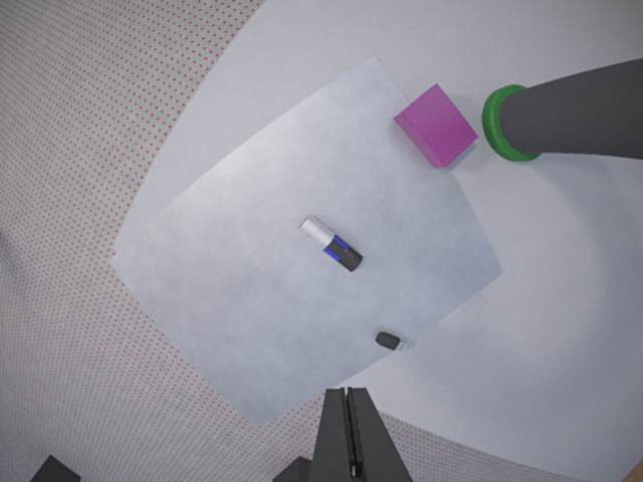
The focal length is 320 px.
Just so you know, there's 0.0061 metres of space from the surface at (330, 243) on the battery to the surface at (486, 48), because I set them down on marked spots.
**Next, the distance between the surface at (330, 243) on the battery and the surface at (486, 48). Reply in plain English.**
I think there's been a mix-up: it looks like 0.293 metres, not 0.0061 metres.

